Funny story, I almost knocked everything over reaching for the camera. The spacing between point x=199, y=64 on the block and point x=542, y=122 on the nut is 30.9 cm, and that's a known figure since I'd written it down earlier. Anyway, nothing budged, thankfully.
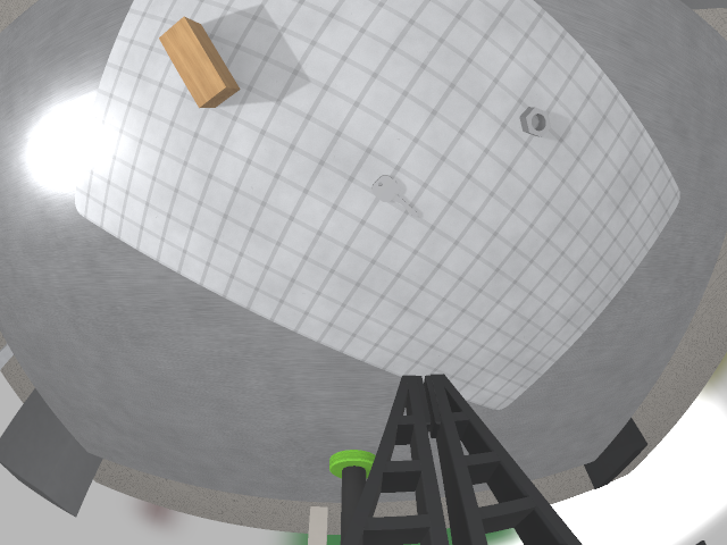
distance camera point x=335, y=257 In camera coordinates, point x=335, y=257 has a depth of 31.9 cm.
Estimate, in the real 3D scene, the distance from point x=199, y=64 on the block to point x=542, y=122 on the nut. From point x=199, y=64 on the block to point x=542, y=122 on the nut it is 30.9 cm.
